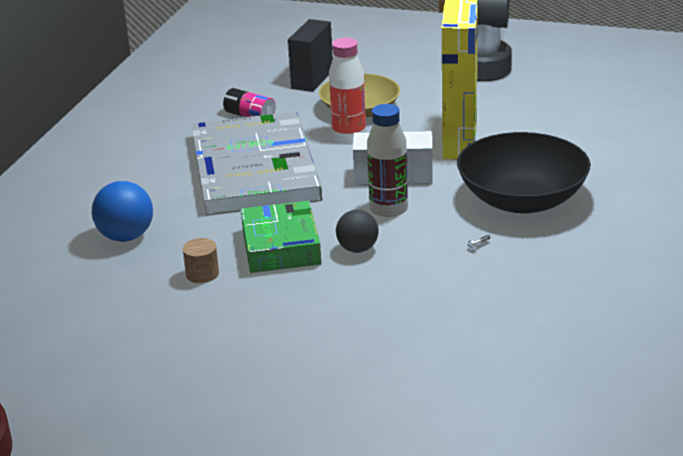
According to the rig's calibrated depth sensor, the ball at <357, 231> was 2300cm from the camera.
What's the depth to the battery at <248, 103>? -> around 168cm
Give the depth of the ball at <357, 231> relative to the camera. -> Roughly 139cm. The 2300cm figure must have the wrong number or unit.
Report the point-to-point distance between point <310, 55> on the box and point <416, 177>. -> around 29cm
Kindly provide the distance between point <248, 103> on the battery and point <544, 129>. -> around 38cm
